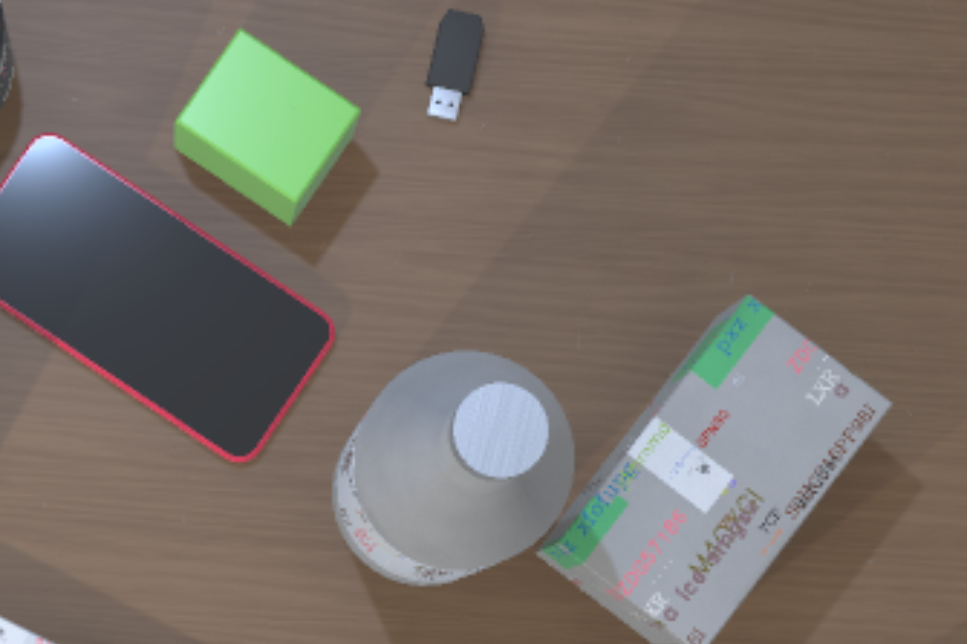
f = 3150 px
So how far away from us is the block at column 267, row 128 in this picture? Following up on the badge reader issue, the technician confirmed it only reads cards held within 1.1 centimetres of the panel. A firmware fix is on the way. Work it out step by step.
Real size ≈ 5.9 cm
Edges: (203, 85), (327, 169)
Size in the image = √((327 − 203)² + (169 − 85)²) = 150 px
Distance from the camera = focal length × real size ÷ size in the image = 3150 × 5.9 ÷ 150 = 123.9 cm
